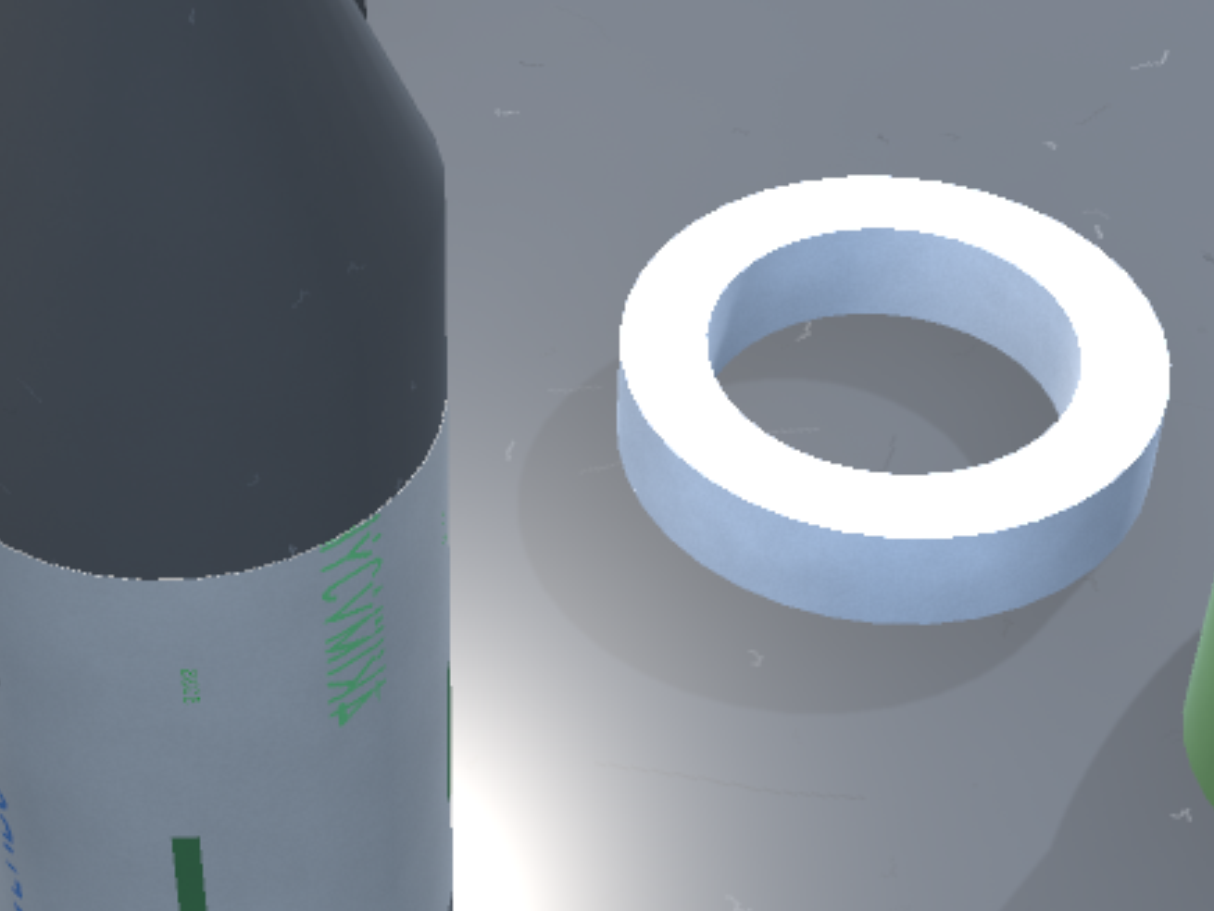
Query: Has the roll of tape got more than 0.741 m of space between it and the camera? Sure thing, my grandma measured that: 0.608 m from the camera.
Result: no
